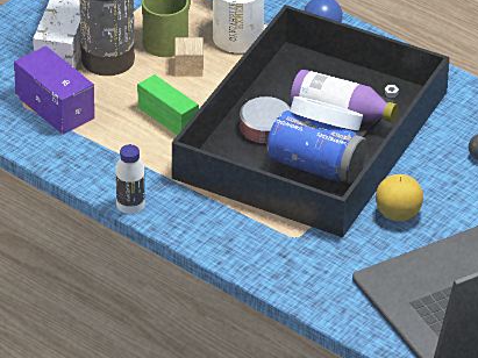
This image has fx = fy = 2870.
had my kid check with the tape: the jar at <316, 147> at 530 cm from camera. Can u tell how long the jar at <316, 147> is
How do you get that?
Distance from the camera ~ 530.0 cm (as stated)
Edges: (270, 131), (363, 163)
Span in pixels = sqrt((363 - 270)**2 + (163 - 131)**2) = 98 px
Physical span = distance from the camera * span in pixels / focal length = 530.0 * 98 / 2870 = 18.1 cm
